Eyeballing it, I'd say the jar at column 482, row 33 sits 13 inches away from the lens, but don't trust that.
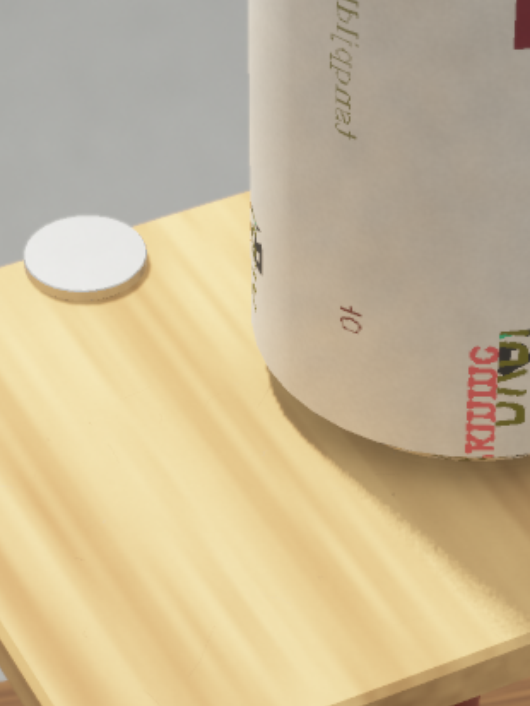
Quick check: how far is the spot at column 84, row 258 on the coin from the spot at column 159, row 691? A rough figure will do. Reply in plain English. About 3 inches.
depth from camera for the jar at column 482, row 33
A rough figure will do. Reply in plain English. The camera is 16 inches from the jar at column 482, row 33.
